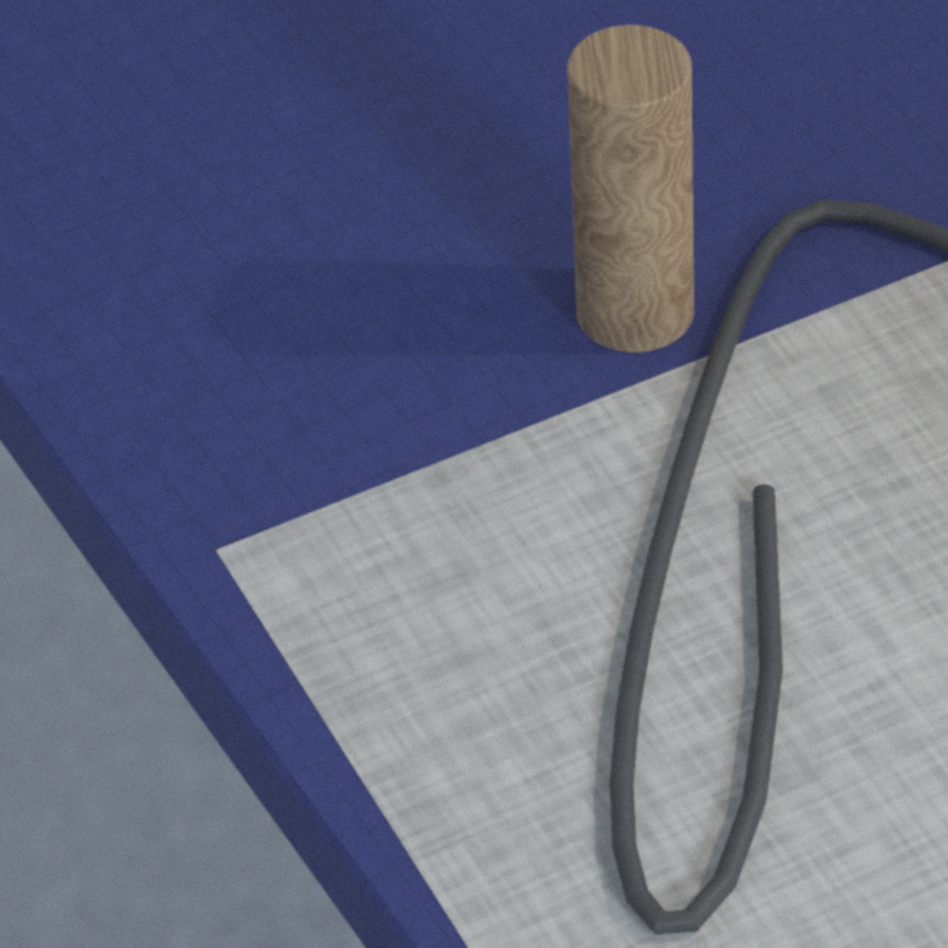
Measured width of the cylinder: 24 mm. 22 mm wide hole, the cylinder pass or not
no
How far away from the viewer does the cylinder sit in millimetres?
858
